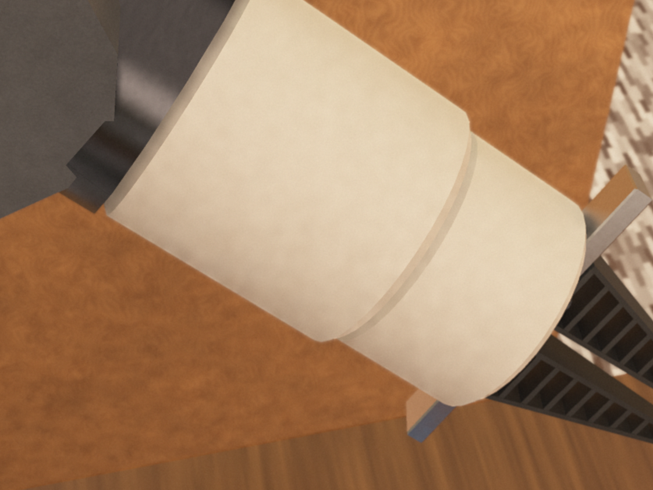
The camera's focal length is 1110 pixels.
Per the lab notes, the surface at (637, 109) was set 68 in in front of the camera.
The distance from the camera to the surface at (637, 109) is 68 in.
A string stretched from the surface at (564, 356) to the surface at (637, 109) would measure 58.8 in.
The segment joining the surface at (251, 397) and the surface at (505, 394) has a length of 28.4 in.
